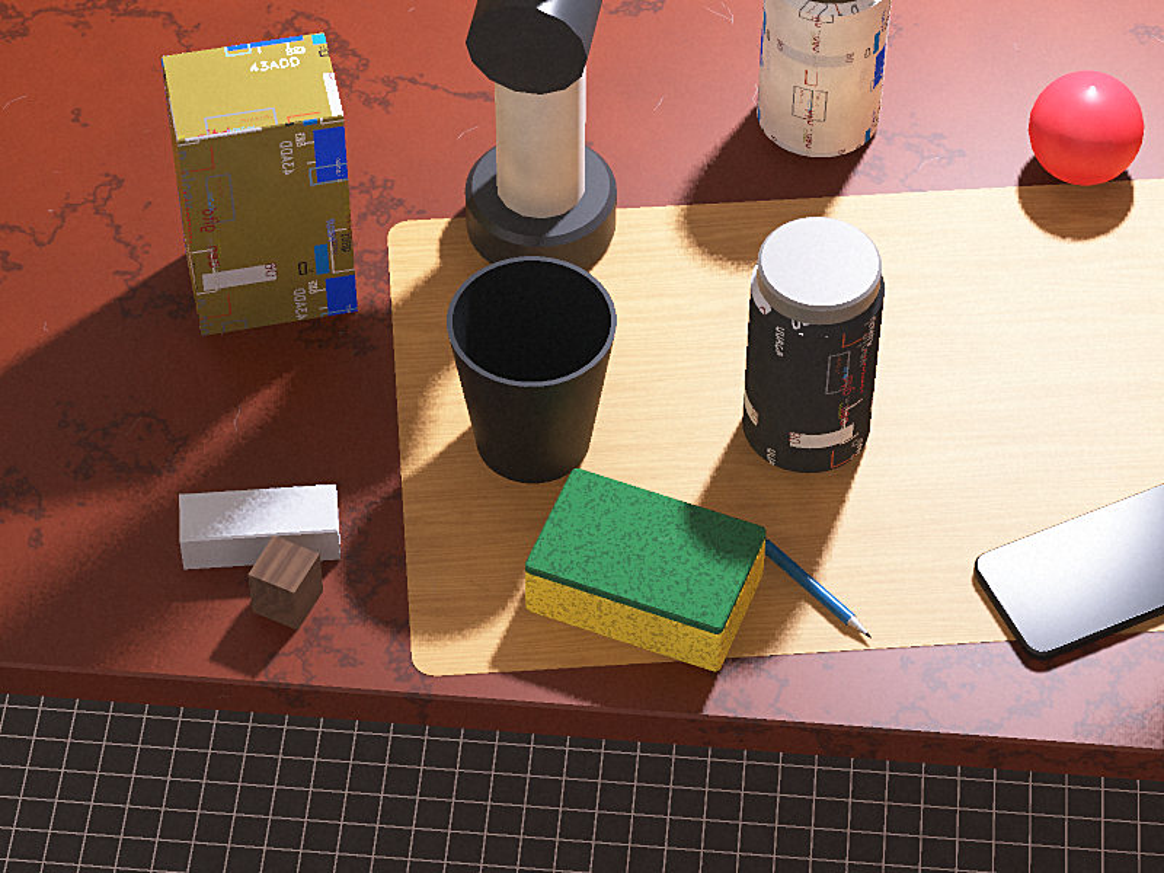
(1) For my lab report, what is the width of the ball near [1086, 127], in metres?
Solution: 0.07 m
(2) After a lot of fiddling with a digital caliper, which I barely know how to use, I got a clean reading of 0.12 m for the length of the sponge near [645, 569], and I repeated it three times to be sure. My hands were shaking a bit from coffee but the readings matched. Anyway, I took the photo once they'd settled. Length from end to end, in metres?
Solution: 0.12 m
